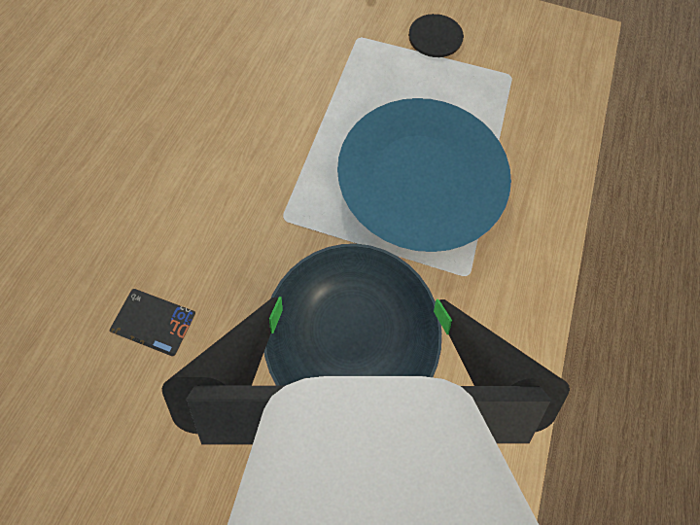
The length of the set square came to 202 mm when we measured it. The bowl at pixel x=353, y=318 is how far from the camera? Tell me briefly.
Approximately 294 mm.
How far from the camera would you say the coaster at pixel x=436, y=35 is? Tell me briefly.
Roughly 397 mm.
